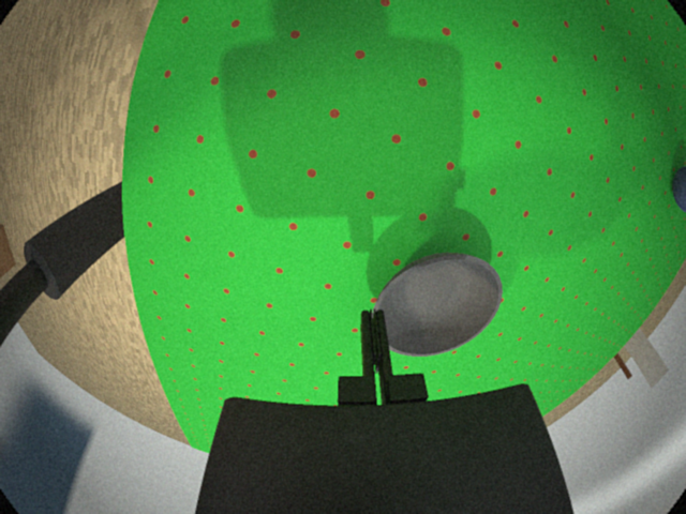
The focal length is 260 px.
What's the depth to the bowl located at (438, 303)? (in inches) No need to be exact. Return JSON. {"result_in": 7}
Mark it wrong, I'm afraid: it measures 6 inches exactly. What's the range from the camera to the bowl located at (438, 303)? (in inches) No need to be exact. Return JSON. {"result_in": 6}
